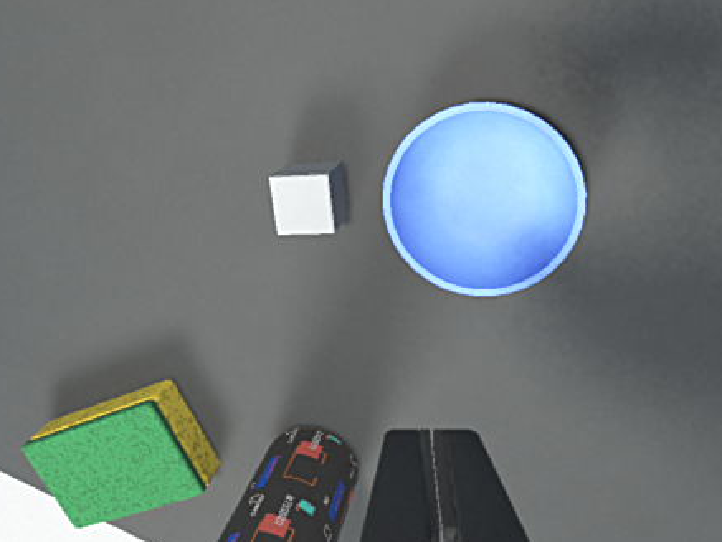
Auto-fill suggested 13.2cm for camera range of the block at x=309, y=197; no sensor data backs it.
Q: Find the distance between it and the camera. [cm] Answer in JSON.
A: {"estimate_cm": 29.4}
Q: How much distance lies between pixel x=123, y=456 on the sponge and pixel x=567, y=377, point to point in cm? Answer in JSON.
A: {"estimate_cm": 24.3}
